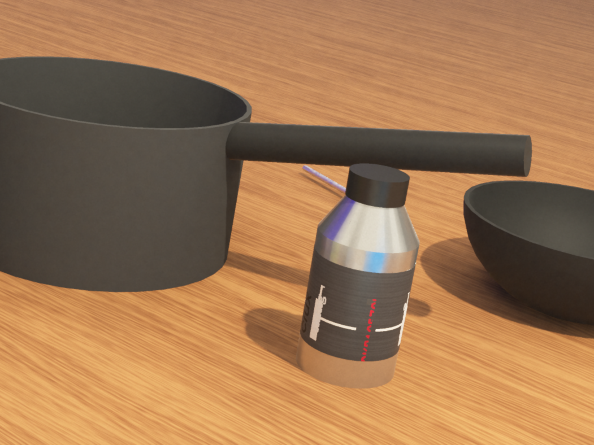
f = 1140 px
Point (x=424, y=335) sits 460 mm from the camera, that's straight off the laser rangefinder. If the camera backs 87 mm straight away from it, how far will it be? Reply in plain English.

That would be 547 mm.

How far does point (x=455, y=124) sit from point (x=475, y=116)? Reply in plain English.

A straight line from point (x=475, y=116) to point (x=455, y=124) would be 47 mm long.

